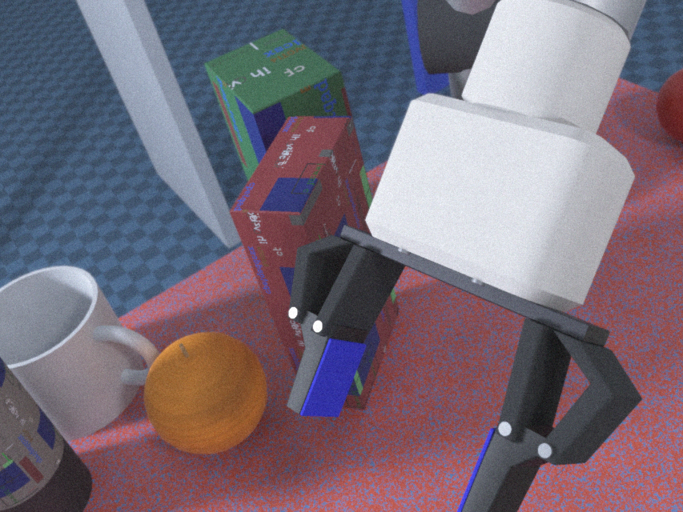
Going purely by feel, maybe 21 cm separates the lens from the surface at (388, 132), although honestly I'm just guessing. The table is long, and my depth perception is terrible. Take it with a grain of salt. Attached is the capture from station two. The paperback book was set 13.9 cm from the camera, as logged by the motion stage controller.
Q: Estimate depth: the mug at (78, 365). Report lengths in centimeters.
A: 48.1 cm
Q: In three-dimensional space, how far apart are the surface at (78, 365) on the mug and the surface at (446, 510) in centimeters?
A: 24.1 cm
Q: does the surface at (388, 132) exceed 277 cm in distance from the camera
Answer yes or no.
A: no
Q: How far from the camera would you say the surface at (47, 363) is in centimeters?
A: 46.7 cm
